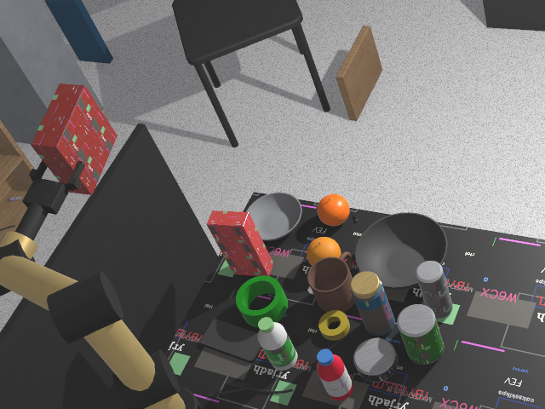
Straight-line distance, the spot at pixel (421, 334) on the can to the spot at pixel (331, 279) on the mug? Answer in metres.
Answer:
about 0.32m
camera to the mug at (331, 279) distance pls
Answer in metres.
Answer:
about 2.1m
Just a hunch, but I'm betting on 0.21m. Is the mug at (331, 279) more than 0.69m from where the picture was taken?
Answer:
yes
